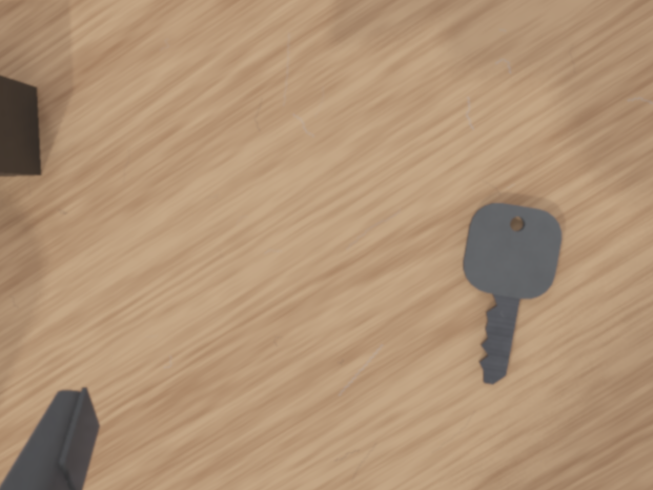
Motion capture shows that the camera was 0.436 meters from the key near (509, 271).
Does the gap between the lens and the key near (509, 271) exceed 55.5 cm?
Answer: No.
